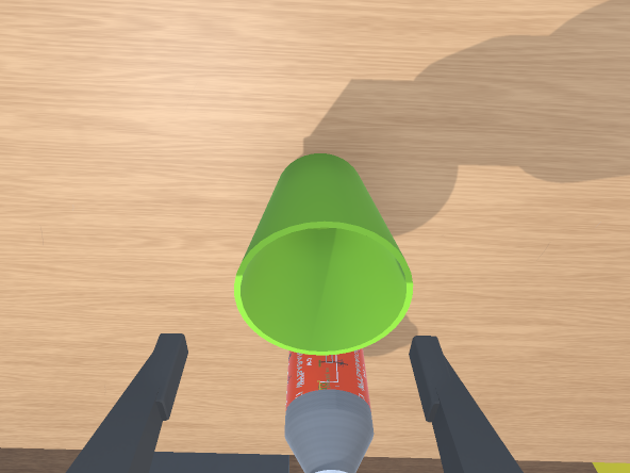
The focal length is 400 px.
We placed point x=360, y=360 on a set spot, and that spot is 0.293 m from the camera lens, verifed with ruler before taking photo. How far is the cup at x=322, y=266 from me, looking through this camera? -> 0.256 m
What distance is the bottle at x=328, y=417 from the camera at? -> 0.246 m
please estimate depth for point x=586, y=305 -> 0.332 m
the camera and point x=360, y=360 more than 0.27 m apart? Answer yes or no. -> yes
